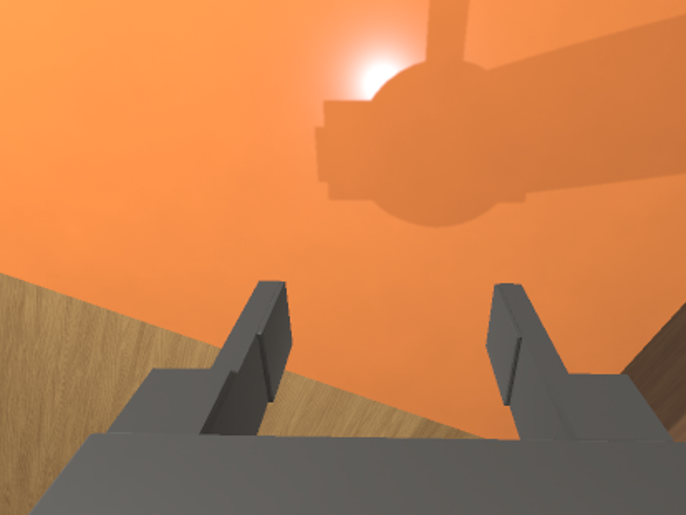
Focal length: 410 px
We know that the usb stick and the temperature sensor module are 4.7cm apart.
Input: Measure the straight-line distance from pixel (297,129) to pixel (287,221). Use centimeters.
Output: 6.4
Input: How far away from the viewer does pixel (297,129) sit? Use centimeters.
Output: 26.3
